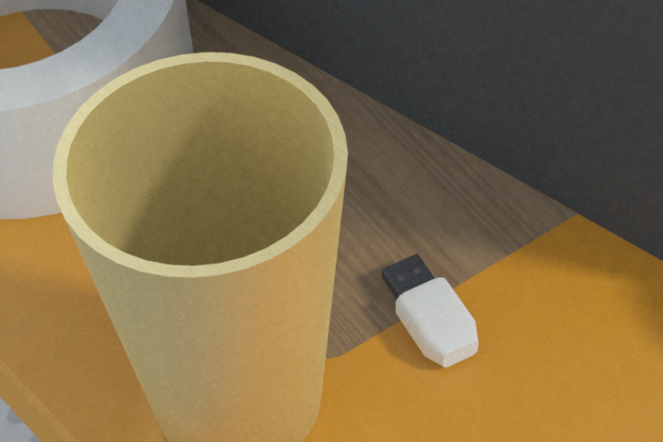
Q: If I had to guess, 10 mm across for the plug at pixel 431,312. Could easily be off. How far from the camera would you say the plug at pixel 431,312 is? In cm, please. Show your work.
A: Actual size ≈ 1.7 cm
Opposite edges: (405, 326), (455, 293)
Size in pixels = √((455 - 405)² + (326 - 293)²) = 60 px
Focal length ≈ 1470 px
Depth = focal length · actual size / size in pixels = 1470 · 1.7 / 60 = 41.6 cm
